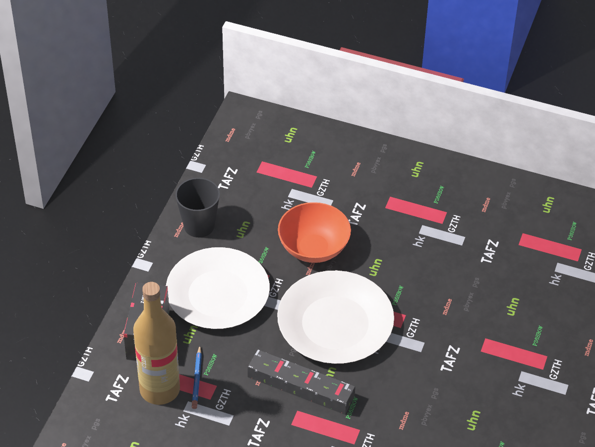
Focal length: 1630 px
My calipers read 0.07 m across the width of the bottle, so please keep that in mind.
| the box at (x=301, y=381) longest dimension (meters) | 0.19 |
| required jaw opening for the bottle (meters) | 0.07 |
